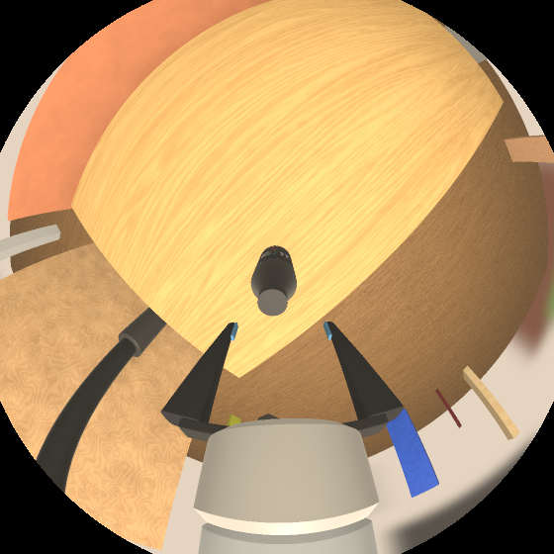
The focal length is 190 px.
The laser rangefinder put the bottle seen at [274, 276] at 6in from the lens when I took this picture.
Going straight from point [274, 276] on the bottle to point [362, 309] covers 32in.
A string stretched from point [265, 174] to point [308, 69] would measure 8in.
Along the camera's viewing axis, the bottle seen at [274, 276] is 6in out.
